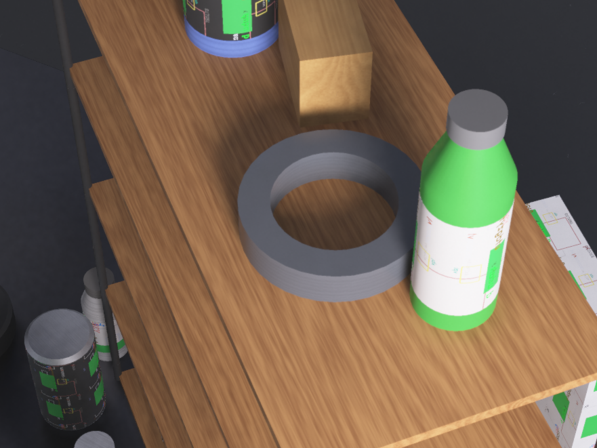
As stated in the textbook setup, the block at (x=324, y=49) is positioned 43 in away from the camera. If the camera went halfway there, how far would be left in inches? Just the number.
21.5

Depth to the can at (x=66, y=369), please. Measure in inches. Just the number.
66.3

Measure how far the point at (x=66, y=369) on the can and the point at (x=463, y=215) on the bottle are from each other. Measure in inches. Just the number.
33.7

